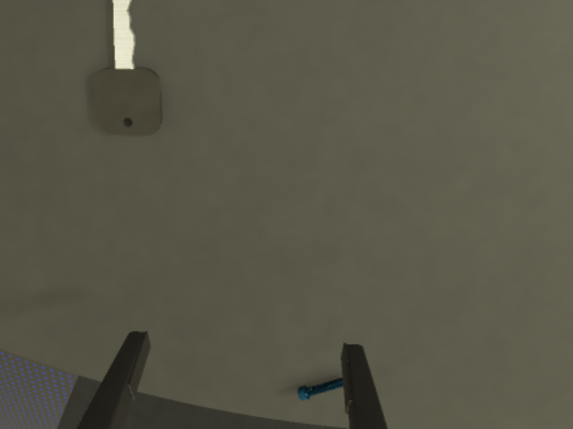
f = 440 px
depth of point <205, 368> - 10 in
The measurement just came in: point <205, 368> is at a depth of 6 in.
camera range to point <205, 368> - 6 in
